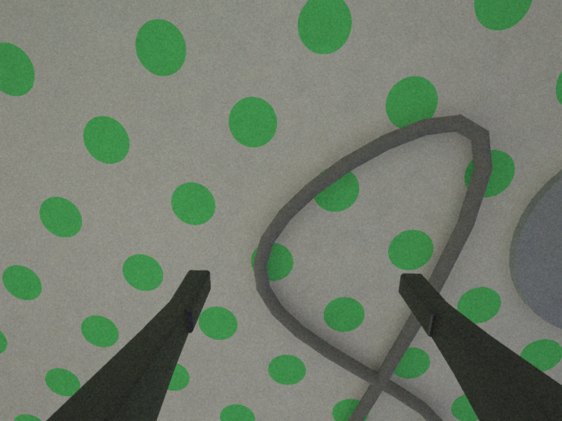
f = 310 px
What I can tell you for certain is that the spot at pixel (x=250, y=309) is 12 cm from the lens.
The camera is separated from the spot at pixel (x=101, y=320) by 12 cm.
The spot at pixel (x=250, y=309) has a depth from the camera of 12 cm.
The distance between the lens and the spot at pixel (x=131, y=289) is 12 cm.
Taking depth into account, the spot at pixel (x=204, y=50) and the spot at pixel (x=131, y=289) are 9 cm apart.
